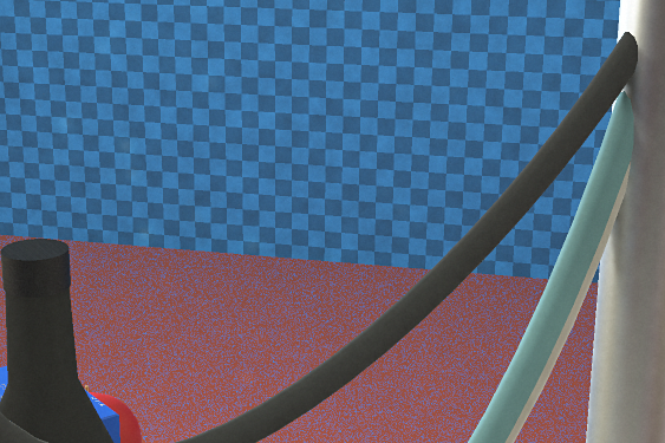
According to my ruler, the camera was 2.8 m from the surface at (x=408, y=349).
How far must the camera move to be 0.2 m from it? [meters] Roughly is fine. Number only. 2.6
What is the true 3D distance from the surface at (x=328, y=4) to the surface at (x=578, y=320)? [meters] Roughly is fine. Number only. 0.9
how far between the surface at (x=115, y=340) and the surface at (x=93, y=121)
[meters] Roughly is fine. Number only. 0.7
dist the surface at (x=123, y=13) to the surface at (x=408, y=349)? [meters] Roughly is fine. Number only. 1.1
